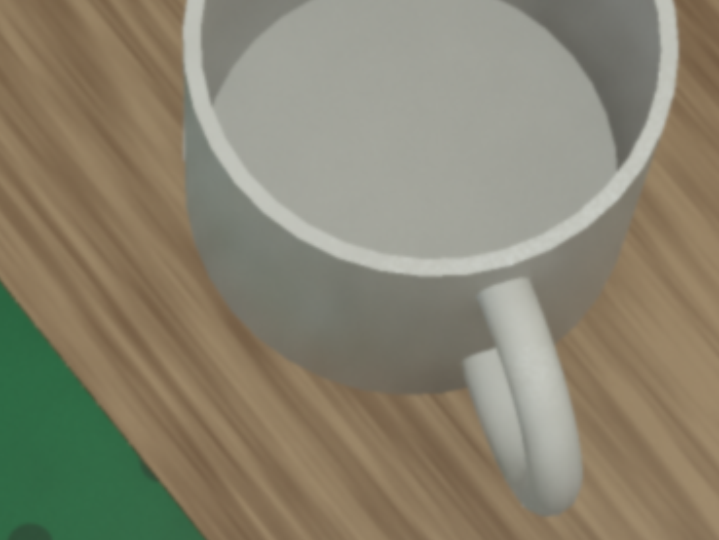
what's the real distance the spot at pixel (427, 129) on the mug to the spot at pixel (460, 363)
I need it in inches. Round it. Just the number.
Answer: 2
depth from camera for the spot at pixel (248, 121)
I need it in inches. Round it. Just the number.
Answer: 29
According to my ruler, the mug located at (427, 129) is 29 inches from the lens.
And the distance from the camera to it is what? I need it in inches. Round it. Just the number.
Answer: 29
